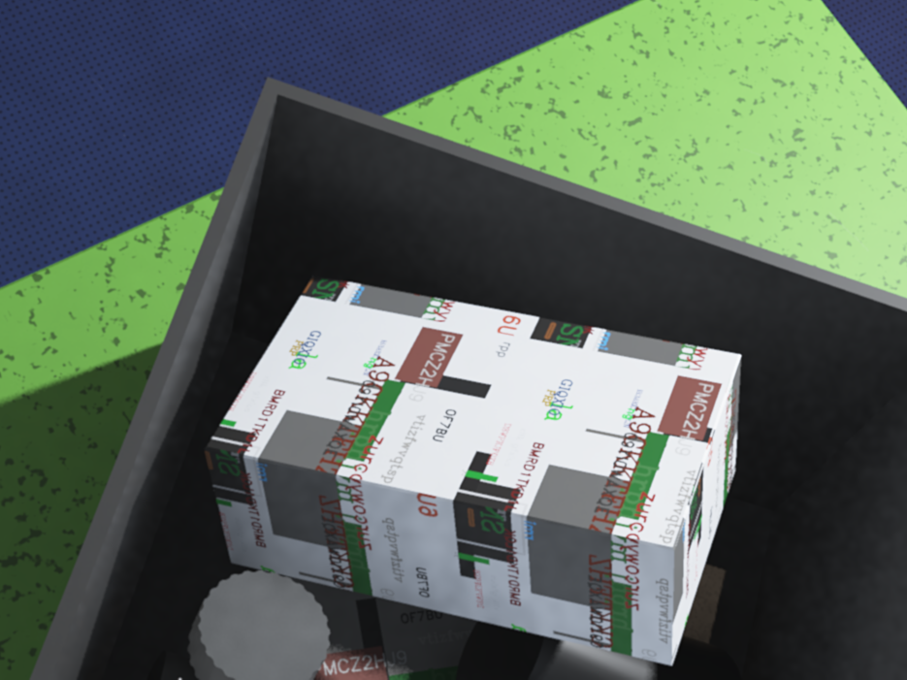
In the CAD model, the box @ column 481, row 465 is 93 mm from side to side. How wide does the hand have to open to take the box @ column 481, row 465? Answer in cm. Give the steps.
Real size = 9.3 cm (from the question)
There's nothing to calculate: the width is 9.3 cm.
